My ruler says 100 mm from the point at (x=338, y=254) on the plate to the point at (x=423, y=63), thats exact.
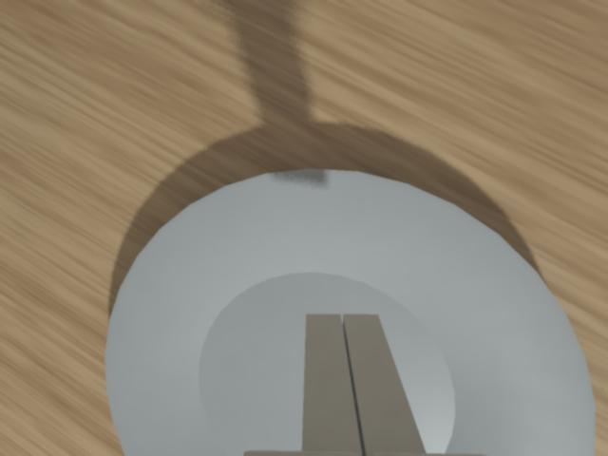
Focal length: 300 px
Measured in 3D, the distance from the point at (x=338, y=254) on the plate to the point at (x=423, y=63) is 100 mm.
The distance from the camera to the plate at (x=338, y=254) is 153 mm.
